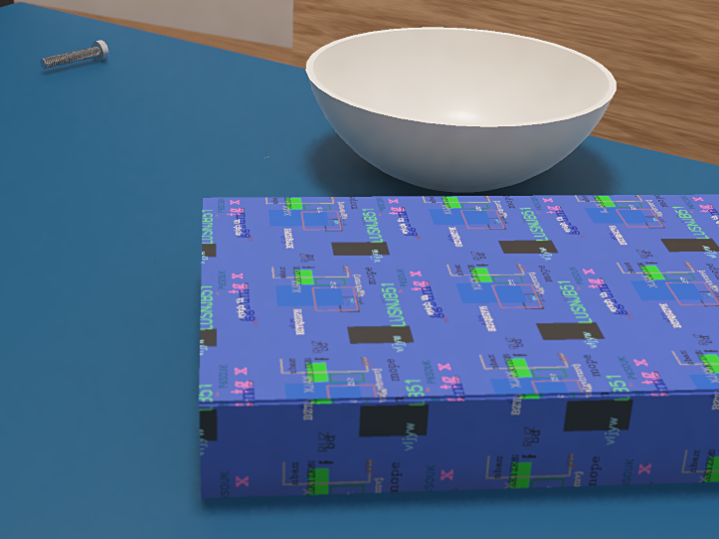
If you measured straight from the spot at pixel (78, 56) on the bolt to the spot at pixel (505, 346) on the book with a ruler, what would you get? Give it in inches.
15.6 inches
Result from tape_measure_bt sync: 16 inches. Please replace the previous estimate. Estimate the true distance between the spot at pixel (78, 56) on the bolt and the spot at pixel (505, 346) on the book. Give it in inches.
16 inches
